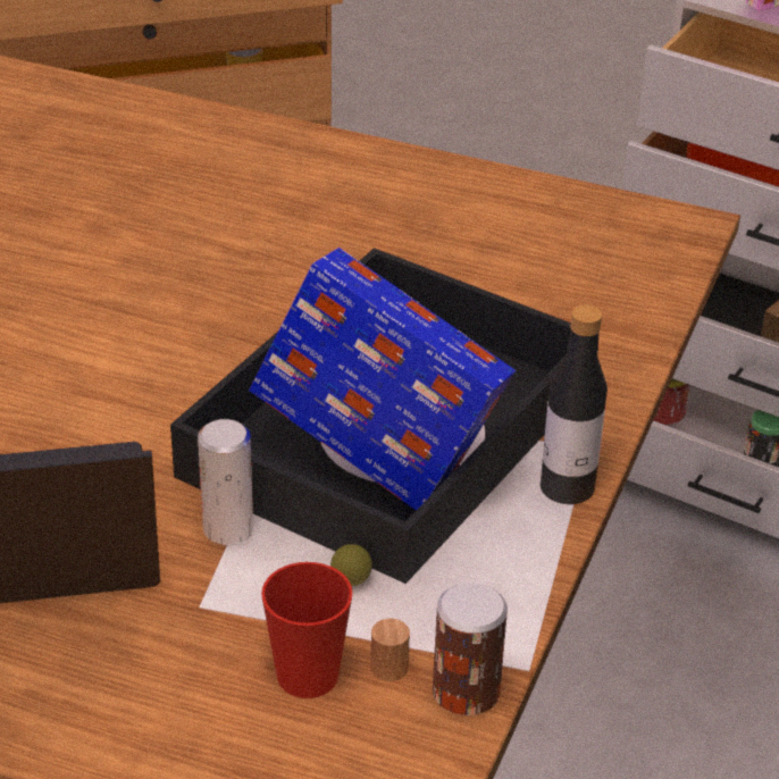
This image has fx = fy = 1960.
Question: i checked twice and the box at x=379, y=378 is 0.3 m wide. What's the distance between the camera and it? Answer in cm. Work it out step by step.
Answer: Actual span ≈ 30.0 cm (given)
Edges: (286, 315), (470, 443)
Span in pixels = √((470 − 286)² + (443 − 315)²) = 224 px
Distance from the camera = focal length × actual span / span in pixels = 1960 × 30.0 / 224 = 262.5 cm
